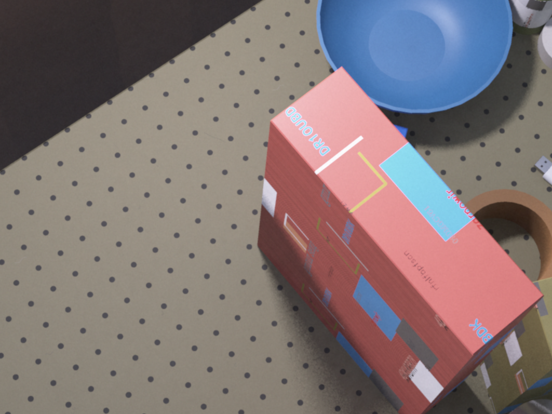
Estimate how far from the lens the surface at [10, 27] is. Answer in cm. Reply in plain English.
Depth: 144 centimetres.

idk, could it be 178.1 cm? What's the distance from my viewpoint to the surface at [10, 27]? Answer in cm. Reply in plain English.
Estimated at 144 centimetres.

